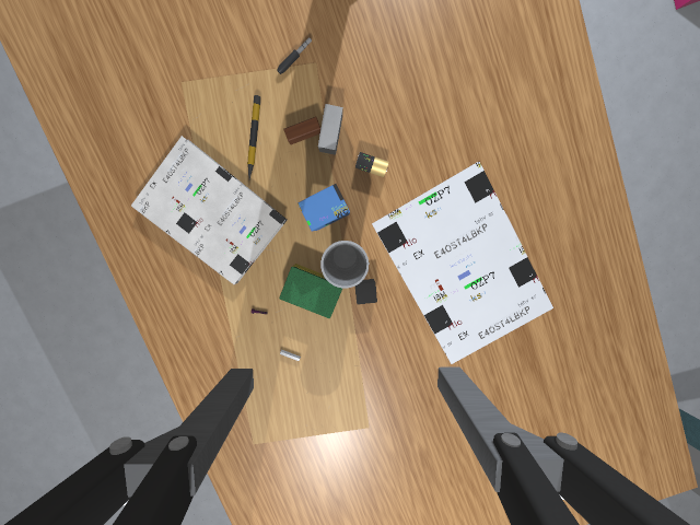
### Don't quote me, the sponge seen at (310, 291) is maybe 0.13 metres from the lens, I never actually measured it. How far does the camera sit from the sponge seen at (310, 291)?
Roughly 0.481 metres

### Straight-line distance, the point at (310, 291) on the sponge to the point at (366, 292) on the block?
Roughly 0.094 metres

